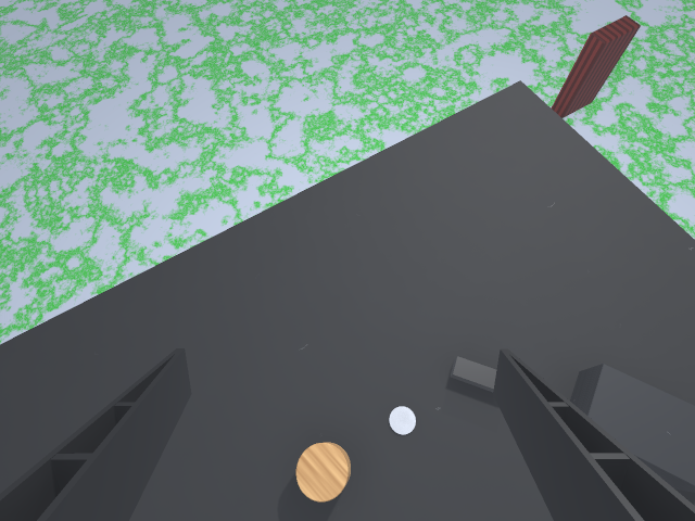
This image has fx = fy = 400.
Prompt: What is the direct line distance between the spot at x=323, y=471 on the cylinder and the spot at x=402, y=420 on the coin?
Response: ~3.5 inches

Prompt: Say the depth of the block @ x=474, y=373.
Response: ~14.6 inches

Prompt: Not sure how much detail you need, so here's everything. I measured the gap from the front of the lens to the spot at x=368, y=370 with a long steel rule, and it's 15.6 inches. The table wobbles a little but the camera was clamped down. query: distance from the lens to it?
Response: 15.6 inches

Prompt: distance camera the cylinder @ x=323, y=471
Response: ~12.9 inches

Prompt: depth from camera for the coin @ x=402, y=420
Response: ~14.7 inches

